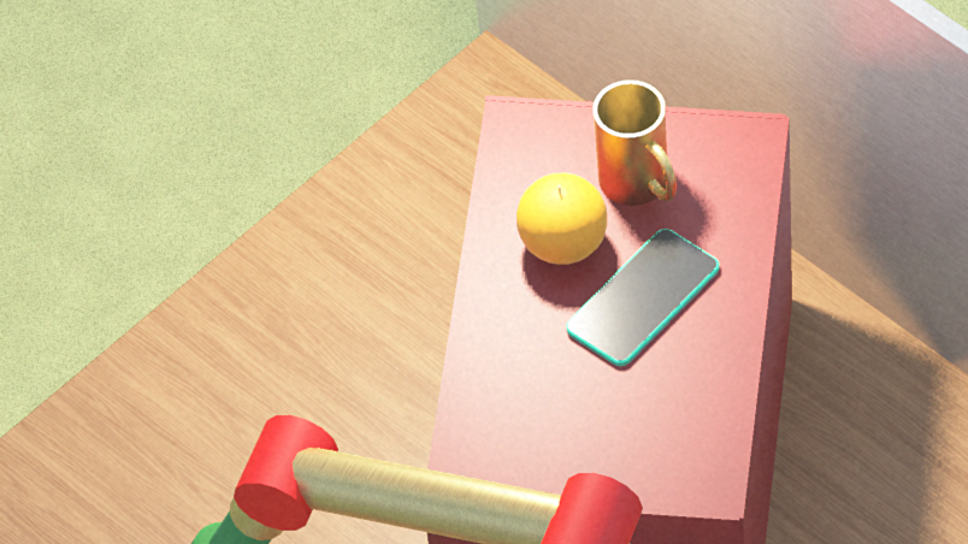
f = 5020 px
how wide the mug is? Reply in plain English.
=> Somewhere near 0.07 meters.
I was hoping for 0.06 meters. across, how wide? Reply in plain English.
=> Maybe 0.07 meters.
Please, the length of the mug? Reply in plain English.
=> 0.12 meters or so.
